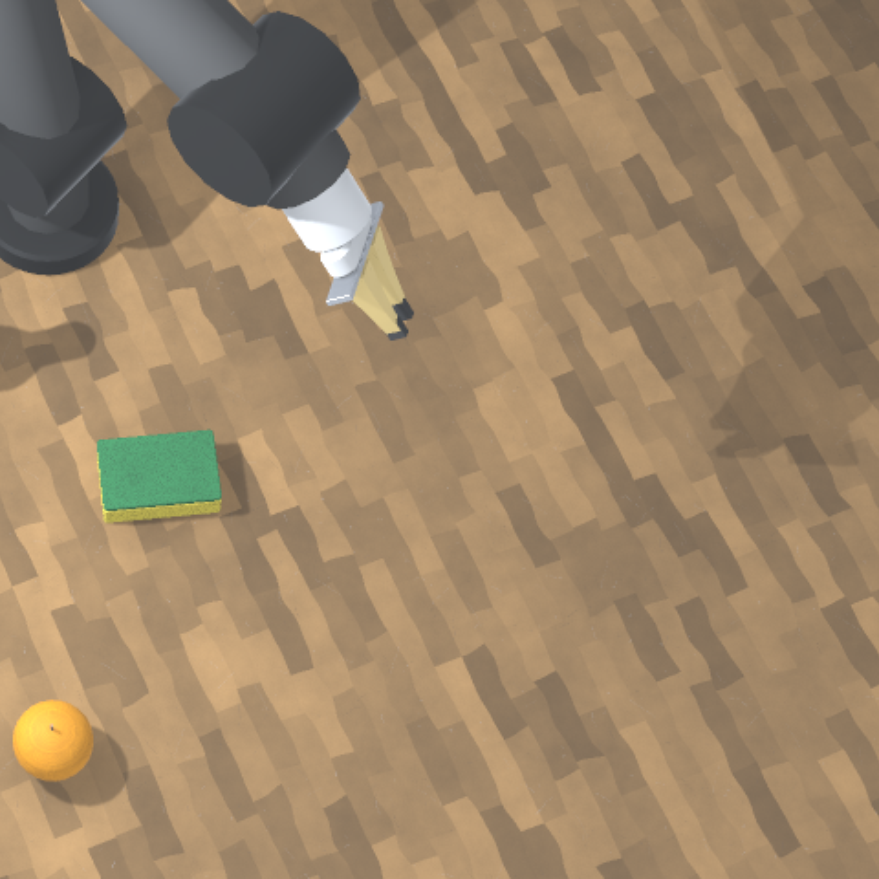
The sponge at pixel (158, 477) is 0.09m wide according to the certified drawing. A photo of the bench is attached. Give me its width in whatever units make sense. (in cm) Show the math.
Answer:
True size ≈ 9.0 cm (from the question)
So the width is 9.0 cm.
